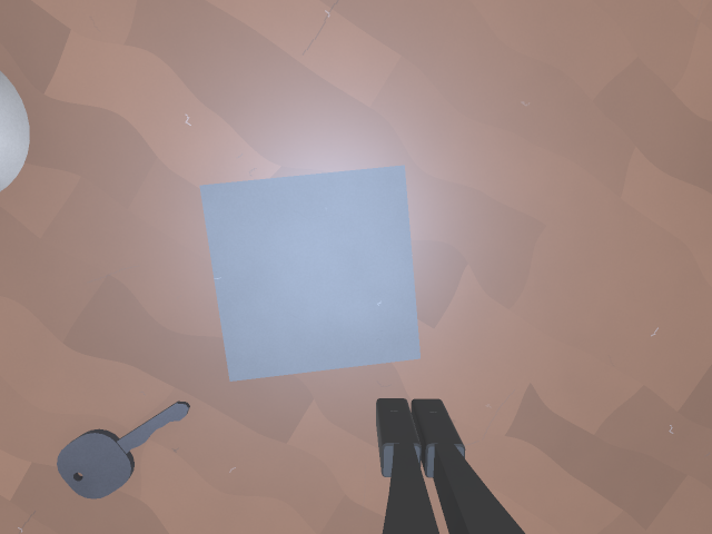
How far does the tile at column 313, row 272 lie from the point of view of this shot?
162 mm
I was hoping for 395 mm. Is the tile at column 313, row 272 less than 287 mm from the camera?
yes
